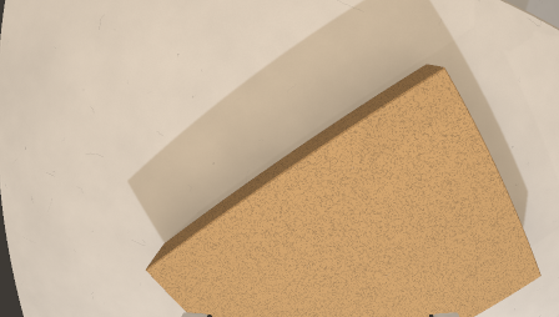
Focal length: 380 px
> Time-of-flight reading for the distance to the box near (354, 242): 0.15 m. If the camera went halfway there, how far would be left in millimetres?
75mm.
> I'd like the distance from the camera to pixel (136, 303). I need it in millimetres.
207mm.
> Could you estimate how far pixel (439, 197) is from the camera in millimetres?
140mm.
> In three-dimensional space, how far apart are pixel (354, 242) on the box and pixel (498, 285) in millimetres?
75mm.
